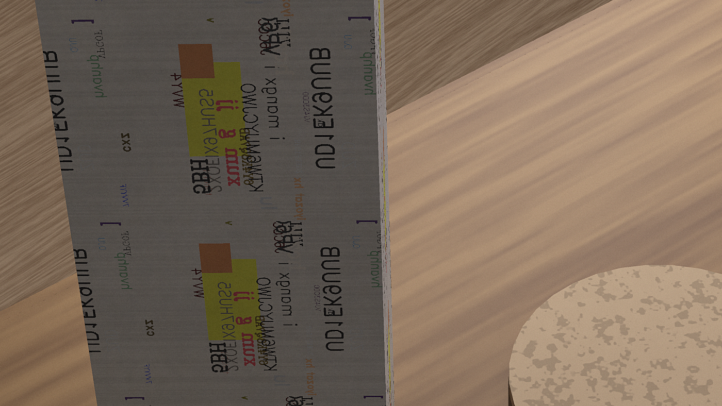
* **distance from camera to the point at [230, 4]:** 19in
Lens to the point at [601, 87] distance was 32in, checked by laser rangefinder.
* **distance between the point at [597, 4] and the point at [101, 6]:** 99in
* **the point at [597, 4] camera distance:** 118in
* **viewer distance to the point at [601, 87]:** 32in
